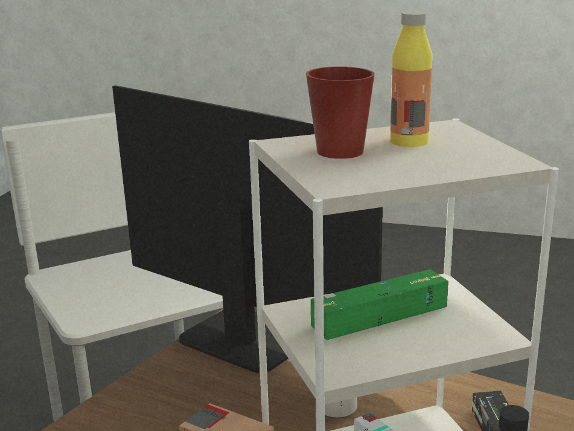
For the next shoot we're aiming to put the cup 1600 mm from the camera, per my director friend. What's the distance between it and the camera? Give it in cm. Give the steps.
Physical size ≈ 6.7 cm
Edge pixels: (311, 112), (368, 112)
Apparent size = 368 − 311 = 57 px
Focal length ≈ 850 px
Distance from the camera = focal length × physical size ÷ apparent size = 850 × 6.7 ÷ 57 = 99.9 cm
